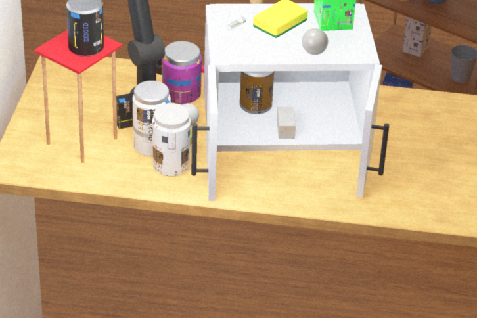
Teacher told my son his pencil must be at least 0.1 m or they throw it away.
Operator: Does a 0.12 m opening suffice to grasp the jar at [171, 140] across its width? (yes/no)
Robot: yes
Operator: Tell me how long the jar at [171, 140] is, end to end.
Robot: 0.16 m
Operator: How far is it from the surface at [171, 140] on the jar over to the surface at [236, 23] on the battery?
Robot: 0.3 m
